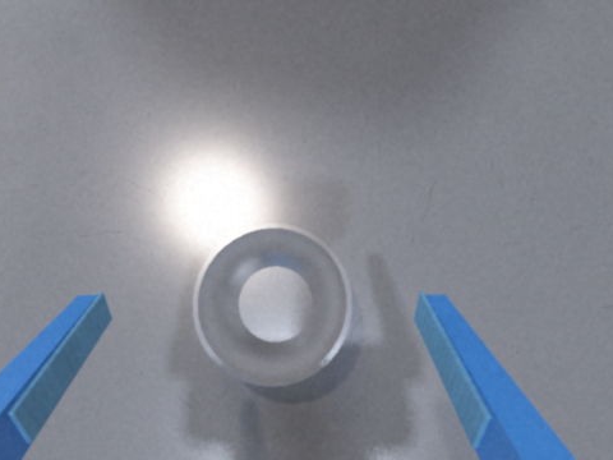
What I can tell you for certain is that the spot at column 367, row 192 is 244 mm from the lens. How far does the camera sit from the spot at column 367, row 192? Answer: 244 mm
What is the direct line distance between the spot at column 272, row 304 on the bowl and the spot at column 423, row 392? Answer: approximately 104 mm
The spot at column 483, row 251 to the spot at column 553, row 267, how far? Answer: approximately 43 mm
